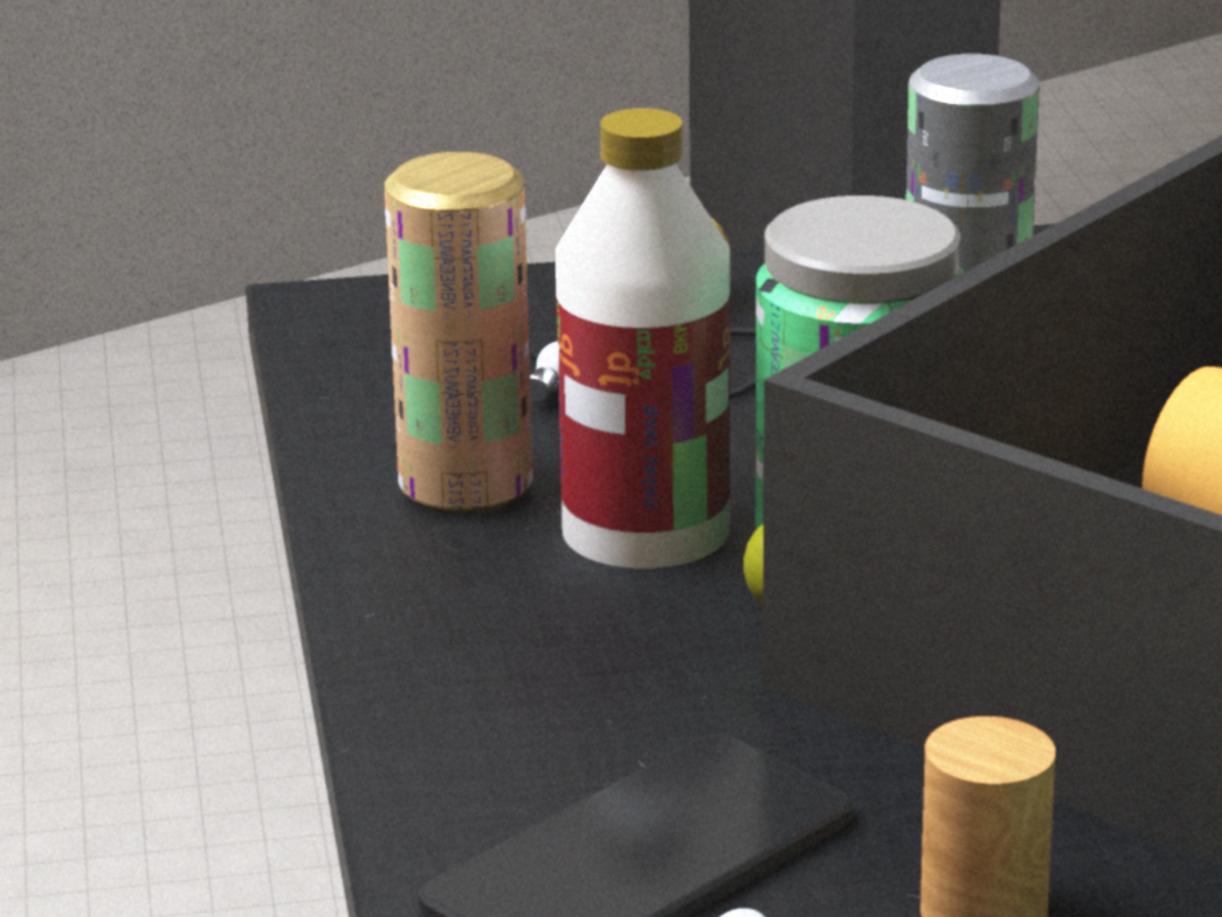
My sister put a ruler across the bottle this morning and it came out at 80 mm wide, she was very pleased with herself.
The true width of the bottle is 80 mm.
